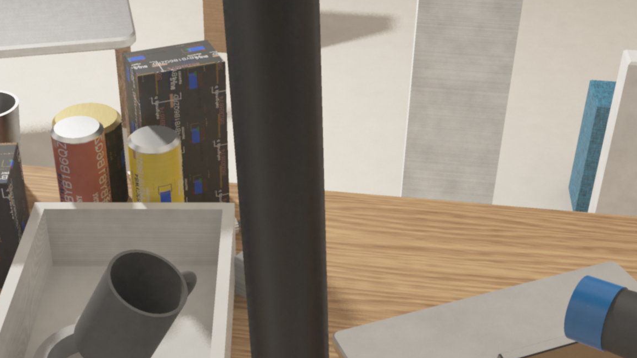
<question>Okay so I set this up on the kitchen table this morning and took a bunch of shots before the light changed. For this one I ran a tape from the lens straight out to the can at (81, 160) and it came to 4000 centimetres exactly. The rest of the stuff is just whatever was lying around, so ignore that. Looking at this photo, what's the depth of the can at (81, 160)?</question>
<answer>I think there's been a mix-up: it looks like 96.5 centimetres, not 4000 centimetres.</answer>
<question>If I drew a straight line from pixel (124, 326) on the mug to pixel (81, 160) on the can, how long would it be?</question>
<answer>Looks like 24.7 centimetres.</answer>
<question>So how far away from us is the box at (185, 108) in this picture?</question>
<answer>Estimated at 100.5 centimetres.</answer>
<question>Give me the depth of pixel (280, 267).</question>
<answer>Somewhere near 53.2 centimetres.</answer>
